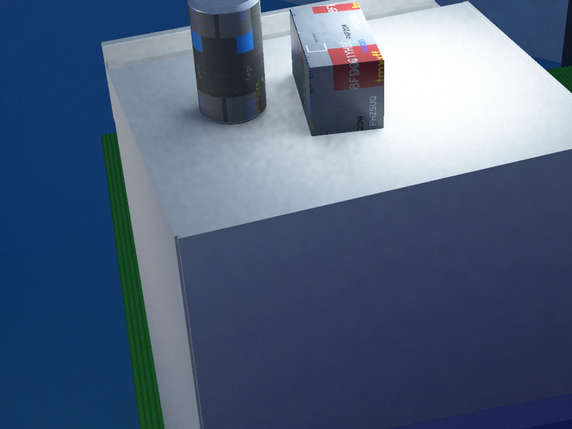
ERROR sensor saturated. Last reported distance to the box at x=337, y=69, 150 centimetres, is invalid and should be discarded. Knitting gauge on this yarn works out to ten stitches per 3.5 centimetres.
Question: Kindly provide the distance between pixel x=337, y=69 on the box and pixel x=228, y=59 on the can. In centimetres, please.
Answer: 10.1 centimetres

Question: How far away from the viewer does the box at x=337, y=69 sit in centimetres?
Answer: 96.8 centimetres

